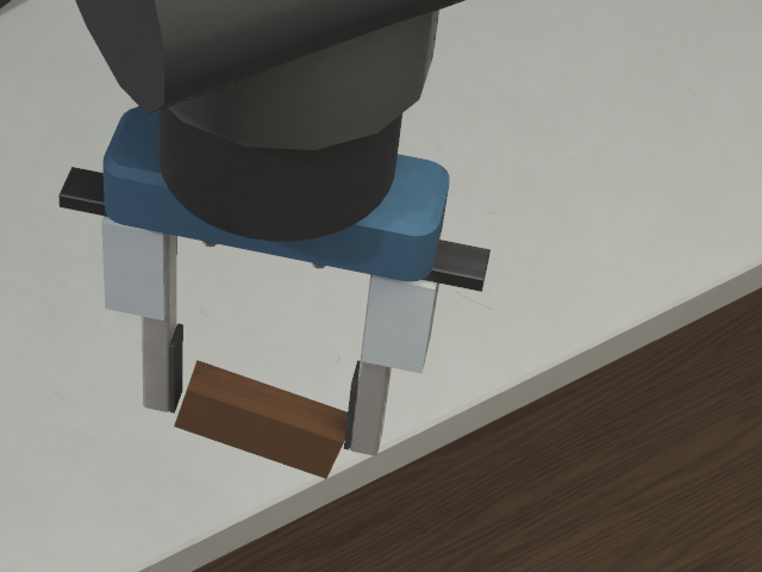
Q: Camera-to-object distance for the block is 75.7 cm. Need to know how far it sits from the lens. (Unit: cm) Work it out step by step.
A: Depth ~ 75.7 cm (given)
No estimate is needed, so the answer is 75.7 cm.
